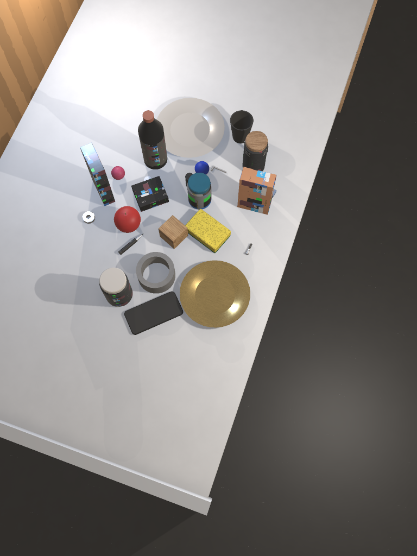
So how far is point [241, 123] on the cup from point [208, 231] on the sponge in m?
0.36 m.
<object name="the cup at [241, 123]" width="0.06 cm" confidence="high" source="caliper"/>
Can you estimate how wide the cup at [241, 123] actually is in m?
It looks closer to 0.06 m, so I'd double-check that 0.06 cm.
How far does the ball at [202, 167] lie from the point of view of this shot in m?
1.76 m.
